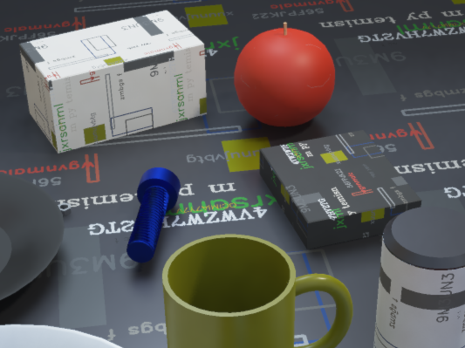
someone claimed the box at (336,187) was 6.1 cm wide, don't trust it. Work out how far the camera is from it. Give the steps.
Real size ≈ 9.3 cm
Endpoints: (277, 200), (400, 175)
Size in the image = √((400 - 277)² + (200 - 175)²) = 126 px
Focal length ≈ 1060 px
Distance from the camera = focal length × real size / size in the image = 1060 × 9.3 / 126 = 78.2 cm
